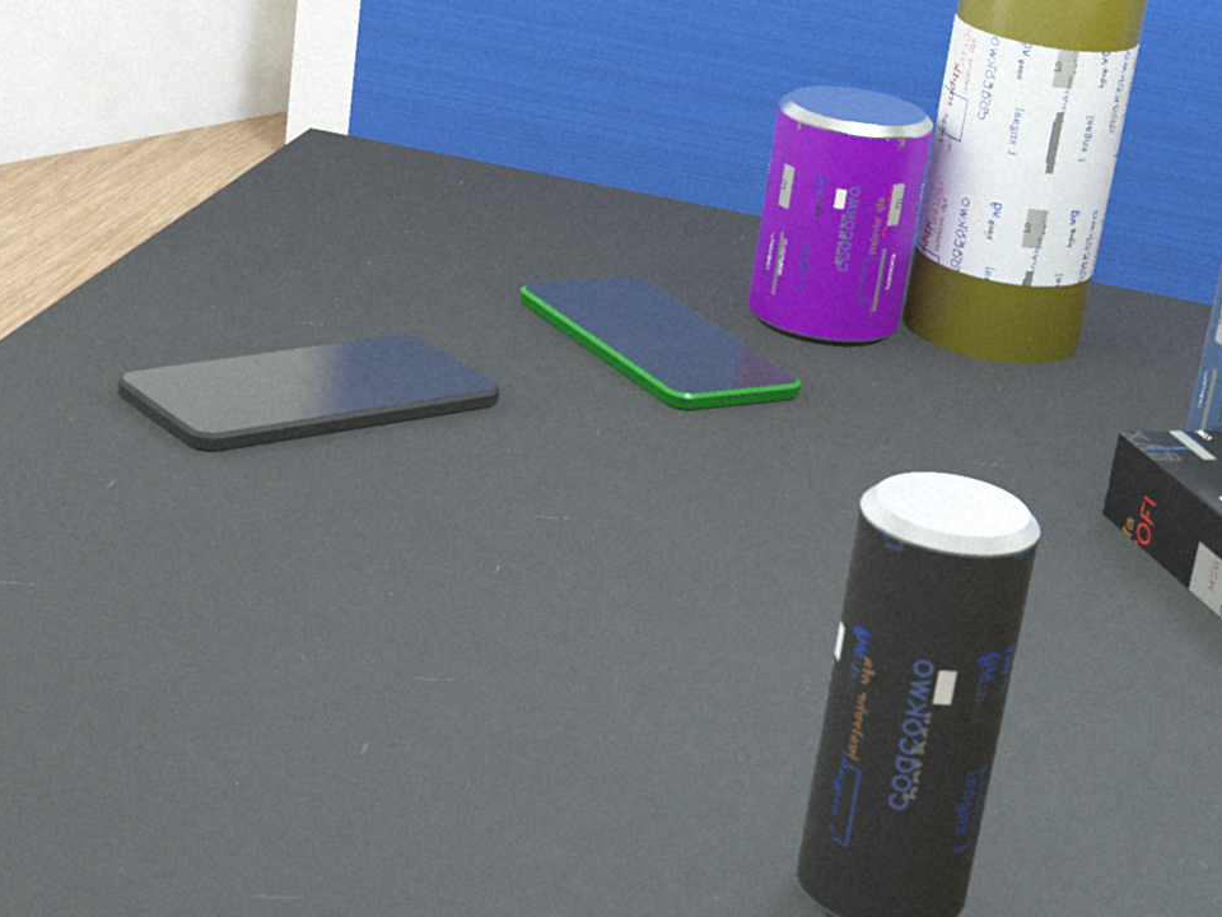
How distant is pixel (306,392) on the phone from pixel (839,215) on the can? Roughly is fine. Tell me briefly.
I'd say 29 cm.
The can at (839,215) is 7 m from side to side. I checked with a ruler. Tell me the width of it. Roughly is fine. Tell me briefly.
7 m can't be right. It looks like about 7 cm.
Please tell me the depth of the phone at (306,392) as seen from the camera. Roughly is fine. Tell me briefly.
Somewhere near 118 cm.
